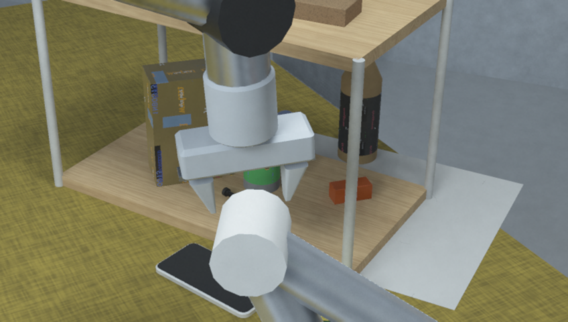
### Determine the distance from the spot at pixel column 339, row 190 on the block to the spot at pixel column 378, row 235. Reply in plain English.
Measured point to point, the spot at pixel column 339, row 190 on the block and the spot at pixel column 378, row 235 are 9.3 centimeters apart.

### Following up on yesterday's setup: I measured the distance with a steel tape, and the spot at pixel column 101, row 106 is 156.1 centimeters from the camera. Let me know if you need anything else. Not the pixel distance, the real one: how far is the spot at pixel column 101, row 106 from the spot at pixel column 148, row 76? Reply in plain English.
A straight line from the spot at pixel column 101, row 106 to the spot at pixel column 148, row 76 would be 34.3 centimeters long.

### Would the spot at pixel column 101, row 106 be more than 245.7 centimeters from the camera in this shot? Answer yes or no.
no

